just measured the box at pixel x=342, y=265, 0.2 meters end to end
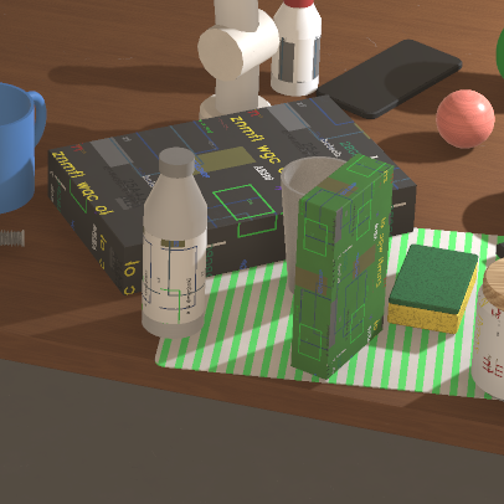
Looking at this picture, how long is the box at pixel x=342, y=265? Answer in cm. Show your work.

Real size = 20.0 cm (from the question)
So the length is 20.0 cm.
